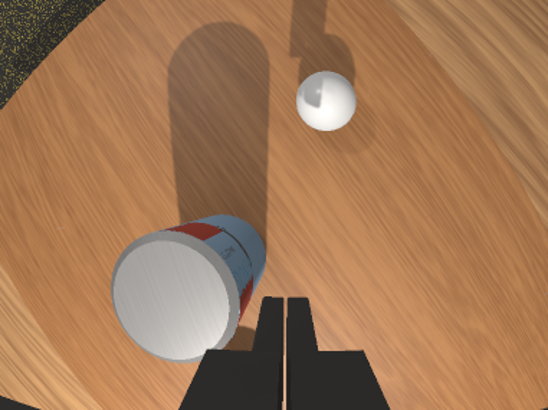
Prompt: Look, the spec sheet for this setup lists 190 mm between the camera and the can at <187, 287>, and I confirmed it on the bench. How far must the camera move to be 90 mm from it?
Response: It works out to 100 mm.

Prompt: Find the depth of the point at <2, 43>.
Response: The depth is 526 mm.

